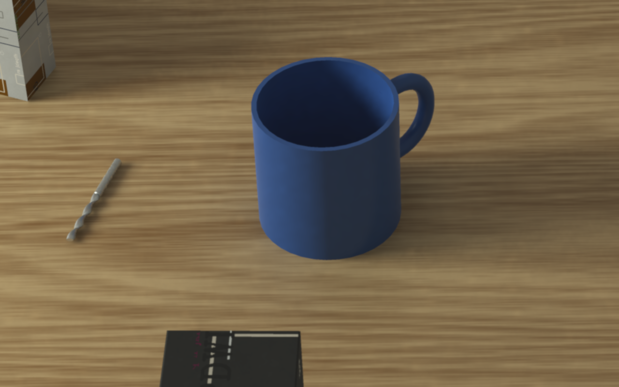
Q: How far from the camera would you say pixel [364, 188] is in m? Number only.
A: 1.31
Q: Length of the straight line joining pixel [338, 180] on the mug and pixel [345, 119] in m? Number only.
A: 0.08
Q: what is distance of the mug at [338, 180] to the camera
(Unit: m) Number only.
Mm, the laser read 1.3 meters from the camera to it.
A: 1.3
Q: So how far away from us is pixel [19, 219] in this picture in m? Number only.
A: 1.38
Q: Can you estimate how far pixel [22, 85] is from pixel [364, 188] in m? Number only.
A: 0.26
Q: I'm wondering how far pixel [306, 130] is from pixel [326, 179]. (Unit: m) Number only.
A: 0.09
